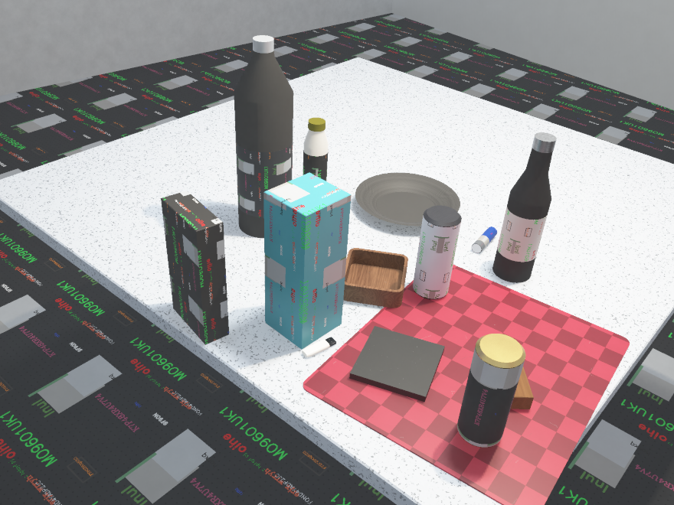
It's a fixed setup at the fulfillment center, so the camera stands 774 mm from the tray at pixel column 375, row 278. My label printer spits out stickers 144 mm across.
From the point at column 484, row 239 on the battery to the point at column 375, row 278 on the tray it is 158 mm.
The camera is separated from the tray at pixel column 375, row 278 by 774 mm.
